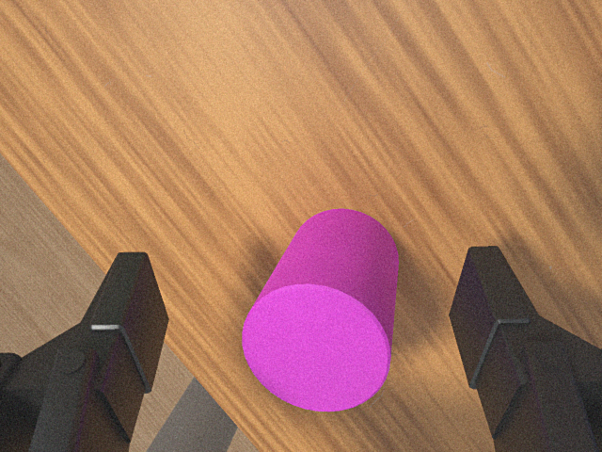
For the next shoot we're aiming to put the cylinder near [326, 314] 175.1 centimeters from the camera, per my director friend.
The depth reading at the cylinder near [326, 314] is 10 centimeters.
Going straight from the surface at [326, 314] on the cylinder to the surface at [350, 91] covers 6.1 centimeters.
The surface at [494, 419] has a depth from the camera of 9.4 centimeters.
